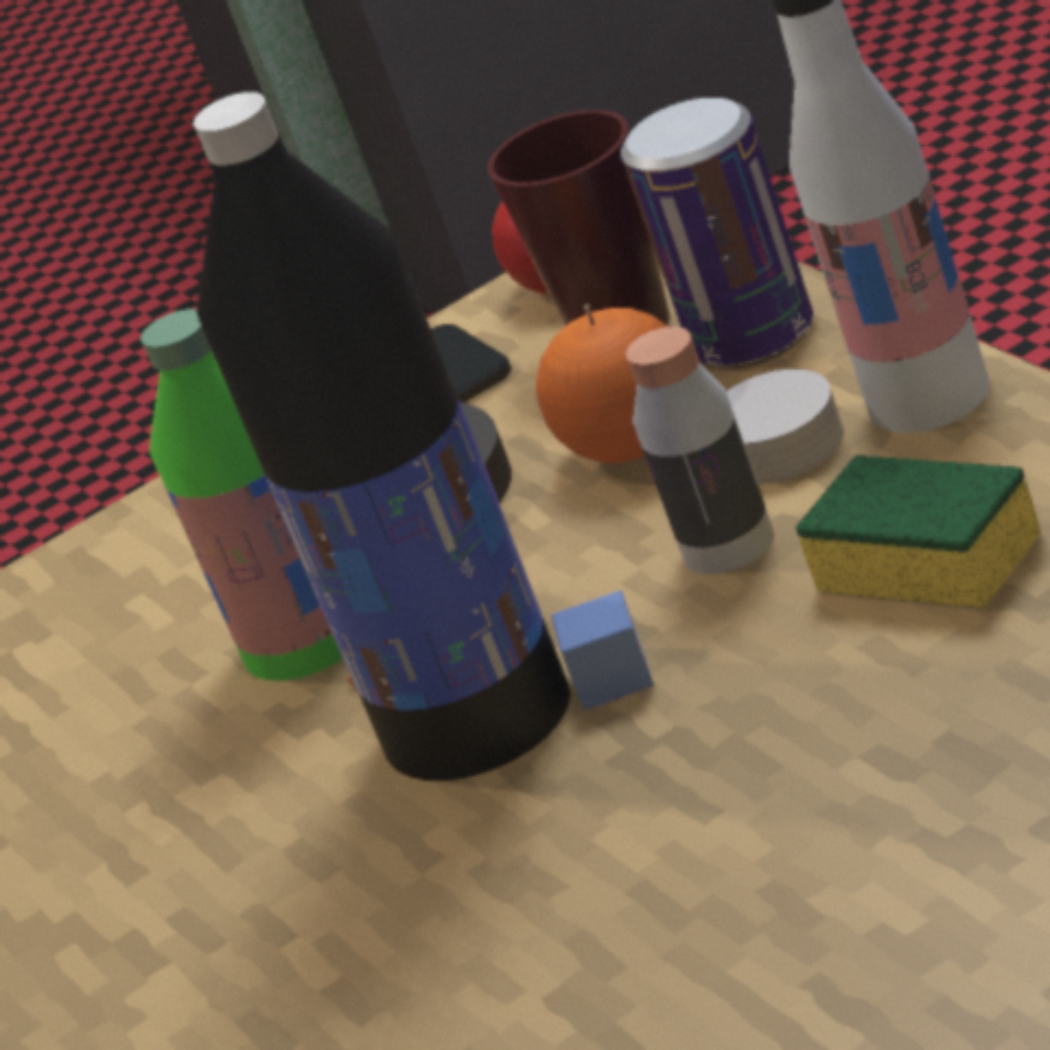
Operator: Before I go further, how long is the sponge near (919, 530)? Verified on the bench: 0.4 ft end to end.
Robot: 0.4 ft
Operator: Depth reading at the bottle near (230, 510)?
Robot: 6.3 ft
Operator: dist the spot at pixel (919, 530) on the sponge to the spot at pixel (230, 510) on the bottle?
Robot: 1.2 ft
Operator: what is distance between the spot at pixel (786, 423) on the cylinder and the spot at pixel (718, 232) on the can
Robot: 0.5 ft
